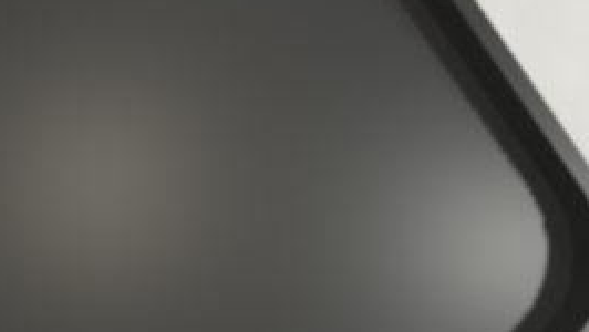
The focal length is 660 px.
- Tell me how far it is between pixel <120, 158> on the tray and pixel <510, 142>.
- 153 millimeters
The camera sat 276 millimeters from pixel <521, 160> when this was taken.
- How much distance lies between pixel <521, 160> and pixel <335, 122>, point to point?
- 79 millimeters
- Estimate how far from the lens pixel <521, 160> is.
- 276 millimeters
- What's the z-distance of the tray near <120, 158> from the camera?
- 225 millimeters
